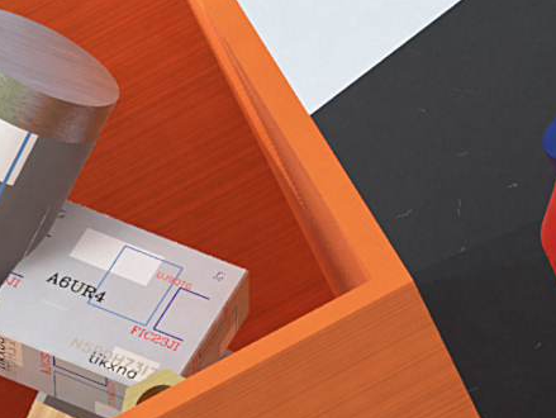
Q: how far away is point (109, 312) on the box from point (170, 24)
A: 0.17 meters
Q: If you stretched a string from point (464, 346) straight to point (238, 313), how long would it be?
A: 0.19 meters
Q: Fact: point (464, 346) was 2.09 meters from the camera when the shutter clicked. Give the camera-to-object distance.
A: 2.09 meters
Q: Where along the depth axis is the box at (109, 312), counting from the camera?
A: 1.9 meters
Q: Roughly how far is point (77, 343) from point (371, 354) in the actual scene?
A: 0.15 meters
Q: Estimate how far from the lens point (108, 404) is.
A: 1.9 meters
